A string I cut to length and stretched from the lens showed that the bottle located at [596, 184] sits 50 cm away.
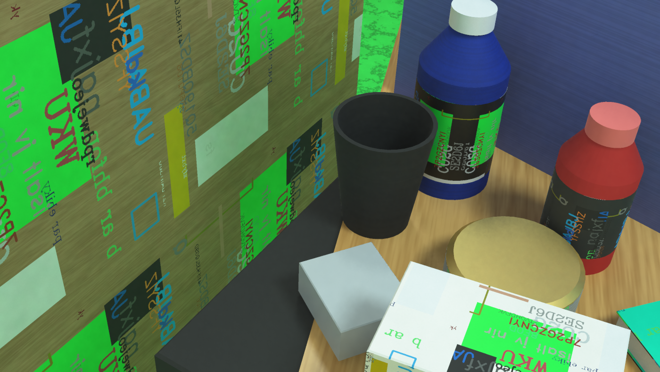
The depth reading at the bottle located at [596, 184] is 50 cm.
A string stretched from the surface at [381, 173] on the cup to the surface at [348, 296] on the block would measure 8 cm.
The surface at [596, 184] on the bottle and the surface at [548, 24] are 13 cm apart.
